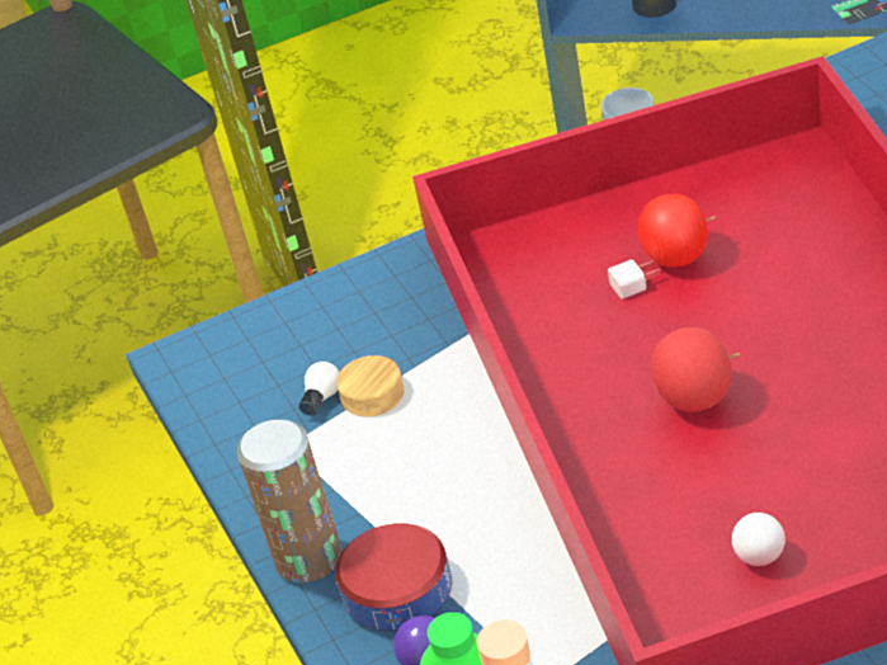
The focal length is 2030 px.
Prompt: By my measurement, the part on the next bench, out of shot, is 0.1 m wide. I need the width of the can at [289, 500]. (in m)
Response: 0.05 m

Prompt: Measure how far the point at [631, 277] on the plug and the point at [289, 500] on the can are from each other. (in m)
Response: I'd say 0.4 m.

